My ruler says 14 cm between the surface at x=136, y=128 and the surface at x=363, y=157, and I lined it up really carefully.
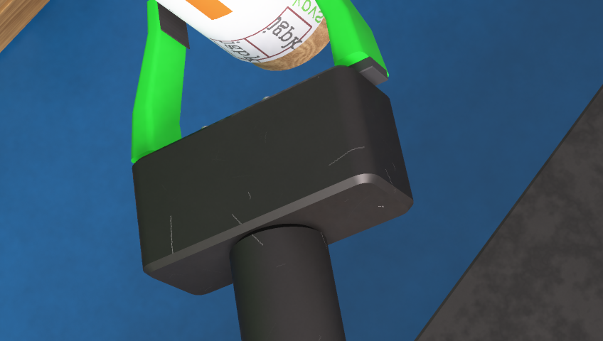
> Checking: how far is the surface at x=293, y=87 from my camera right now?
52.4 cm
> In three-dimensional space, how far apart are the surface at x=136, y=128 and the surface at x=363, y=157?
14 cm
